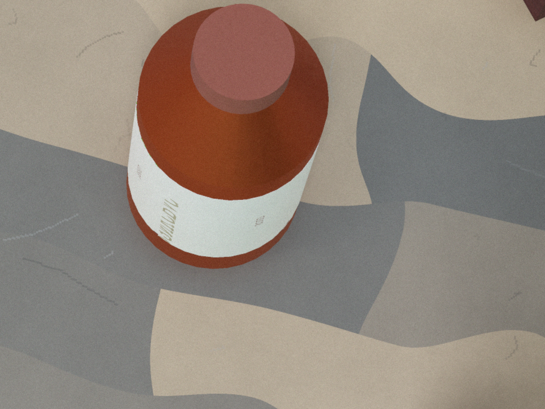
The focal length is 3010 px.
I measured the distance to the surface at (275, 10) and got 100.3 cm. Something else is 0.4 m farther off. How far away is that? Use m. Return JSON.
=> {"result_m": 1.403}
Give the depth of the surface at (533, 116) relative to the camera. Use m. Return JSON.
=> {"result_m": 1}
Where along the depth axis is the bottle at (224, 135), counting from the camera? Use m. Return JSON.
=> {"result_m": 0.874}
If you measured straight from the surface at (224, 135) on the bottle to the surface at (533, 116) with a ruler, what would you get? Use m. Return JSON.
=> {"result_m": 0.161}
